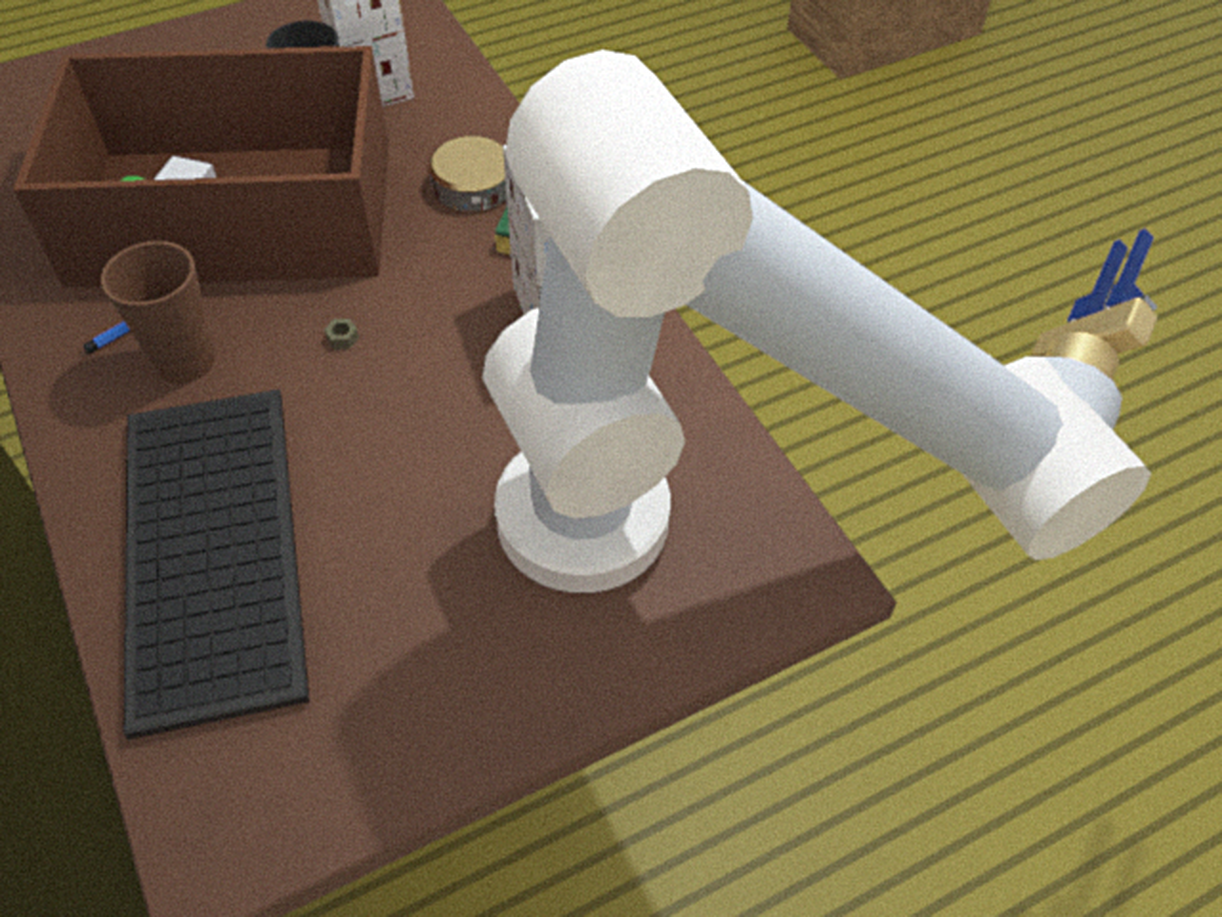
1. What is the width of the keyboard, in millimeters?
Roughly 129 millimeters.
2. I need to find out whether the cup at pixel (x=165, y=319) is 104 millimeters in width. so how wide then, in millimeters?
Roughly 66 millimeters.
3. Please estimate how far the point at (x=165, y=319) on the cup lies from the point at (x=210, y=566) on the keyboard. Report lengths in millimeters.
Roughly 215 millimeters.
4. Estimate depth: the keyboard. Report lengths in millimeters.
Roughly 910 millimeters.
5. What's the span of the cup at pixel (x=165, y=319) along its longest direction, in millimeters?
Roughly 123 millimeters.
